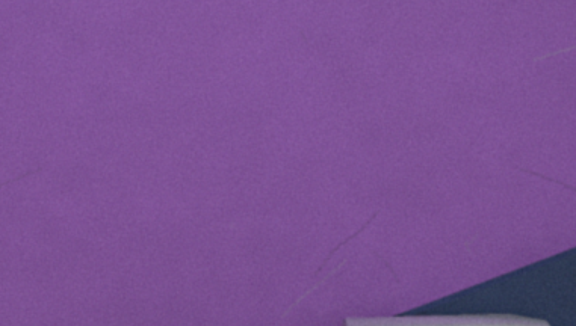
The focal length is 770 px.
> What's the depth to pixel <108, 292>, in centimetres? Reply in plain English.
Pixel <108, 292> sits about 15.1 cm away.
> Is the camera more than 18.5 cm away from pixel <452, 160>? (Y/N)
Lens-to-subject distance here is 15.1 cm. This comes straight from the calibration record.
N
